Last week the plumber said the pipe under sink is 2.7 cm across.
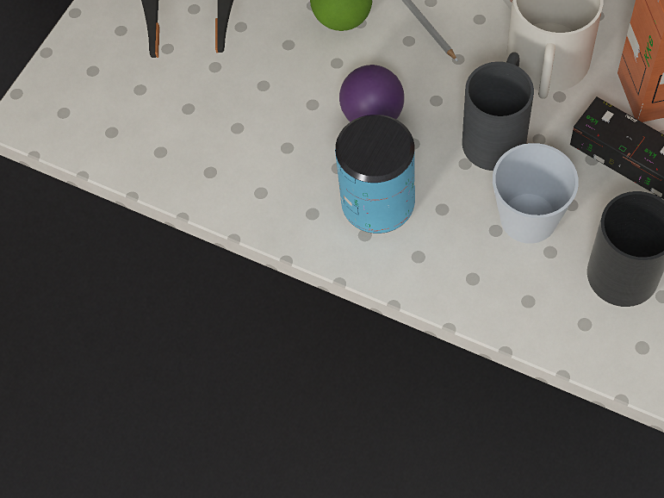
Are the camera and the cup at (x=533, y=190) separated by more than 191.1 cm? nope
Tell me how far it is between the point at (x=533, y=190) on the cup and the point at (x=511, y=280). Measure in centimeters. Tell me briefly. 9.8 cm
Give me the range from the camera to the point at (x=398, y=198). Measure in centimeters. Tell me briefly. Close to 115.4 cm.
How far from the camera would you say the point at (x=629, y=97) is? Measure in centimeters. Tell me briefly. Maybe 125.5 cm.
